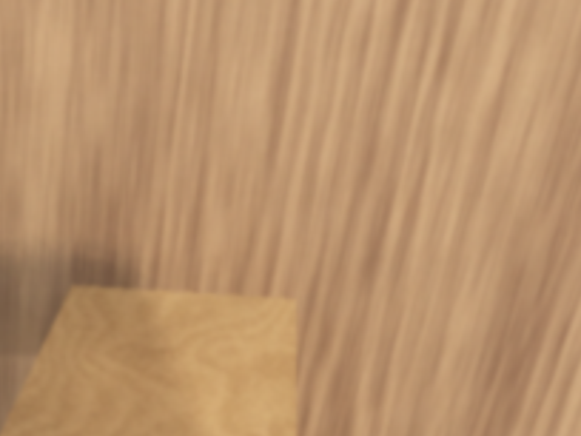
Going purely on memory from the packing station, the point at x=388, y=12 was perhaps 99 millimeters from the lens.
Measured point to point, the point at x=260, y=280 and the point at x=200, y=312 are 10 millimeters apart.
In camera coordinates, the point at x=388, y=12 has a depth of 115 millimeters.
